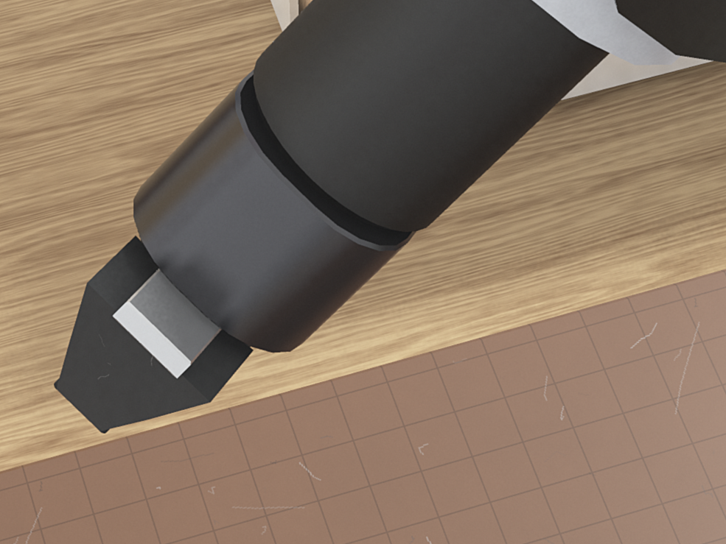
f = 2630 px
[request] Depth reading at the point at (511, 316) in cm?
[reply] 166
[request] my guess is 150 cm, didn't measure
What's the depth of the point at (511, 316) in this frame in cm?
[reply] 166
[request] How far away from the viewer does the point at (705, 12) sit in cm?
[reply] 54.5
